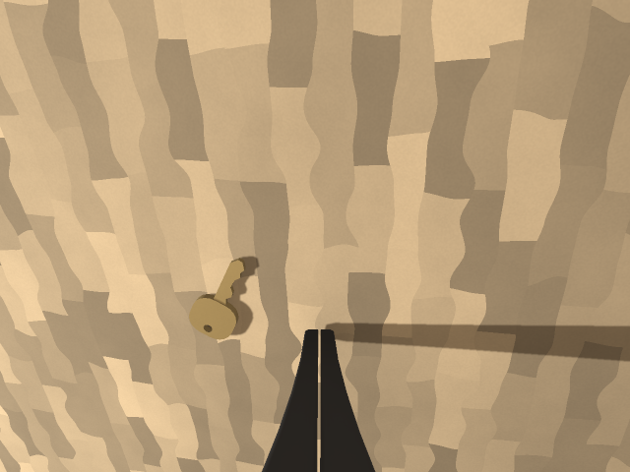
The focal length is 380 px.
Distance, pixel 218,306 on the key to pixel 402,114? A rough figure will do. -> Approx. 10 cm
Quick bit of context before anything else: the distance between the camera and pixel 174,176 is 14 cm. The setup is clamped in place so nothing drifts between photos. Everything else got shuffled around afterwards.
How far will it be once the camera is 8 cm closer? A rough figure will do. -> 6 cm
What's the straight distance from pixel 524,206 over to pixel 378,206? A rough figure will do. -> Approx. 5 cm
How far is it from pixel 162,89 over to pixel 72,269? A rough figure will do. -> Approx. 9 cm
